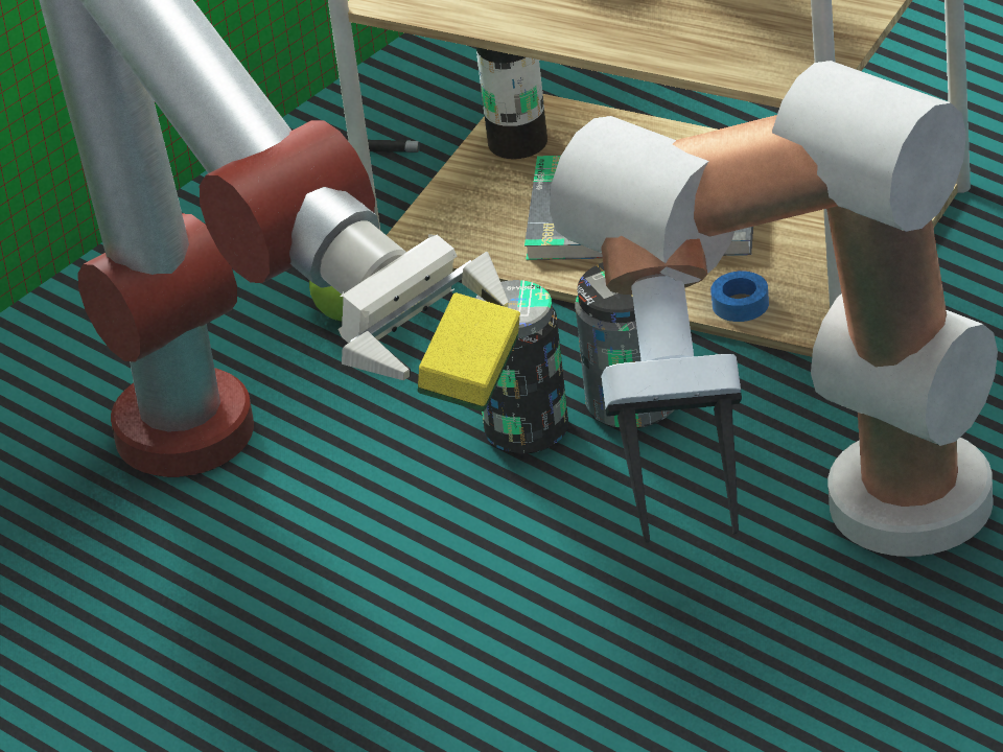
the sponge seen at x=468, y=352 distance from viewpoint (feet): 10.9
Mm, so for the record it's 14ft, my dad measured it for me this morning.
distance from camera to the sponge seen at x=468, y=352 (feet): 14
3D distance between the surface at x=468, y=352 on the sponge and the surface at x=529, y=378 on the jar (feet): 1.9
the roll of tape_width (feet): 0.2
